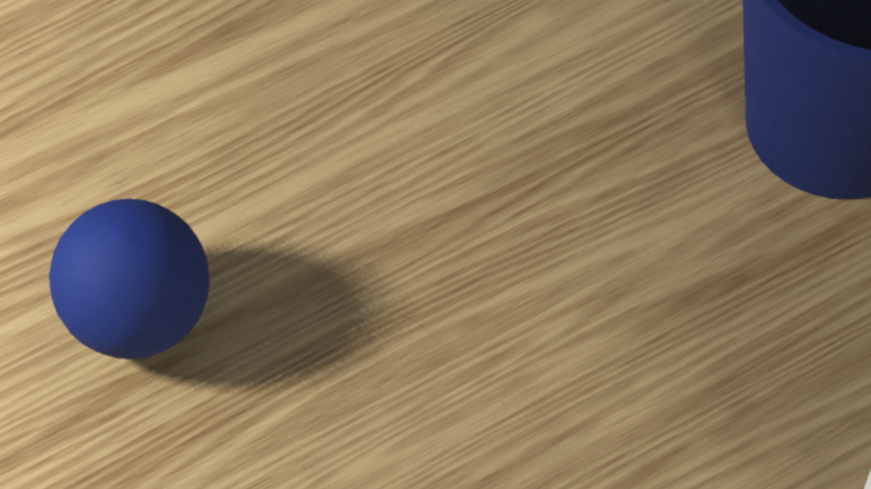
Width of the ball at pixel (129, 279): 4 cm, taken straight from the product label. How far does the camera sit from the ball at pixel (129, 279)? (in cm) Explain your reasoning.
True size ≈ 4.0 cm (given)
Edges: (58, 243), (201, 314)
Size in pixels = √((201 − 58)² + (314 − 243)²) = 160 px
Focal length ≈ 2520 px
Depth = focal length × true size ÷ size in pixels = 2520 × 4.0 ÷ 160 = 63.0 cm
